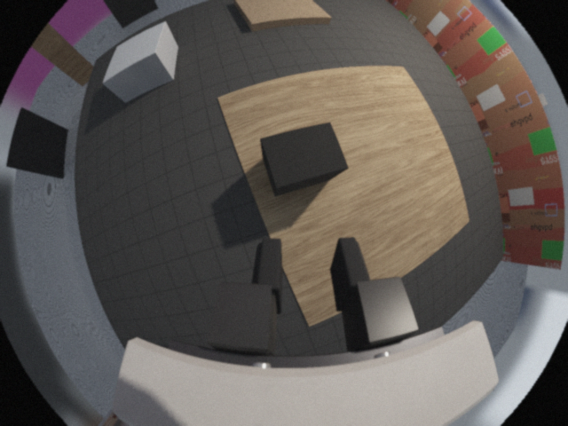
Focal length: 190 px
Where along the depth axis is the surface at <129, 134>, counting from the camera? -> 8.9 inches
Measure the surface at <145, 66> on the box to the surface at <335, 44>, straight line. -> 13.6 inches
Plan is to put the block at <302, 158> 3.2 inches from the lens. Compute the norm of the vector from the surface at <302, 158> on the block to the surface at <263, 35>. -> 11.9 inches
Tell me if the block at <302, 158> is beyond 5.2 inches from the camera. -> yes
